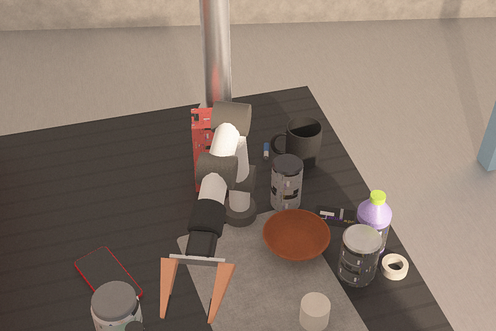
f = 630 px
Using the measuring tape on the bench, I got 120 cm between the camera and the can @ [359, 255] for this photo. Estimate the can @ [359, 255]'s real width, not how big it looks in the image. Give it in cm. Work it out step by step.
Depth = 120.0 cm (your figure)
Edge pixels: (340, 251), (378, 259)
Size in pixels = √((378 − 340)² + (259 − 251)²) = 39 px
Real size = depth × size in pixels / focal length = 120.0 × 39 / 630 = 7.4 cm
